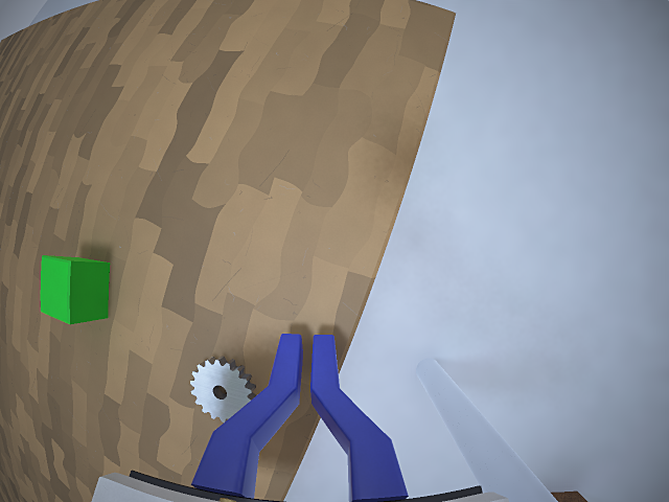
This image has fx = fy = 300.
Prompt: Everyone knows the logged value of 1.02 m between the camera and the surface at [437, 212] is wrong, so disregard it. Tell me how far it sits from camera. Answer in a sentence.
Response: Measured from the camera, the surface at [437, 212] is 1.05 m away.

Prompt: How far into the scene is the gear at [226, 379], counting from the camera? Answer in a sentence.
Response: Along the camera's viewing axis, the gear at [226, 379] is 0.13 m out.

